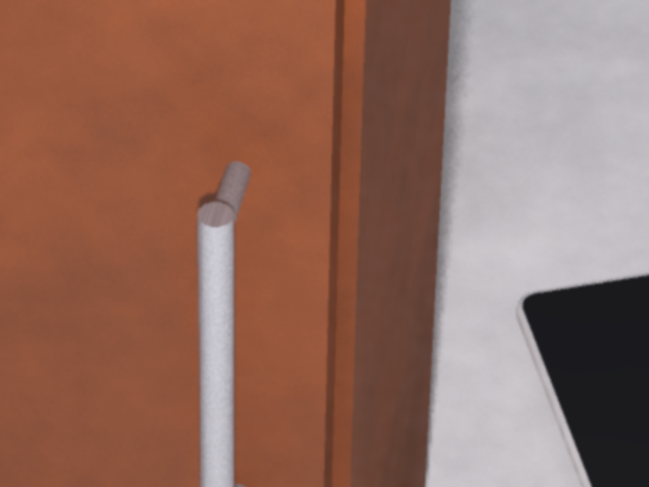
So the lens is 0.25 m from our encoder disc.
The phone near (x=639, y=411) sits 1.56 m from the camera.
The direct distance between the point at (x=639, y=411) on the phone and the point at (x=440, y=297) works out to 0.11 m.
